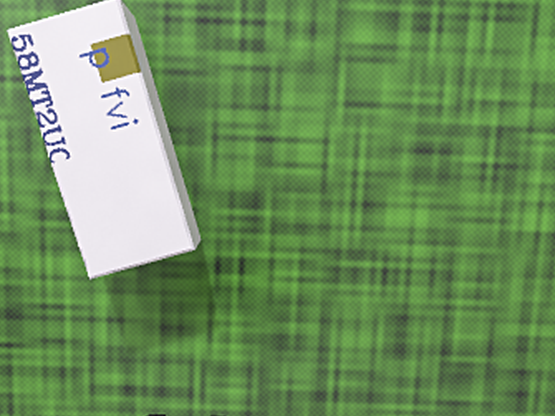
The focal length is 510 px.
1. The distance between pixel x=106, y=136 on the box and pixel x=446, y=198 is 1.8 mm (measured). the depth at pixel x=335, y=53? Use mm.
152 mm.
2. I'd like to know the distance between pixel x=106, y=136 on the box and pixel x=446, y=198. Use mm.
I think there's been a mix-up: it looks like 100 mm, not 1.8 mm.
